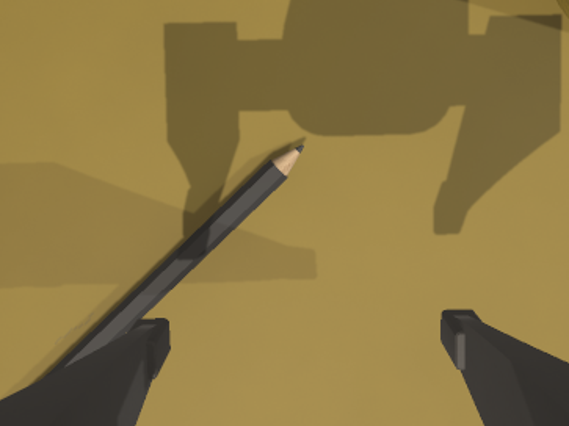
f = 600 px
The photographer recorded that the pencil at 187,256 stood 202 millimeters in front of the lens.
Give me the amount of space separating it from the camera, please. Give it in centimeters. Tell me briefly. The stated value is 20.2 cm.
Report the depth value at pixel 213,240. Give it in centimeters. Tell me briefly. The camera is 20.1 cm from pixel 213,240.
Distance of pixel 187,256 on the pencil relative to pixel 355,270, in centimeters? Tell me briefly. I get 5.8 cm.
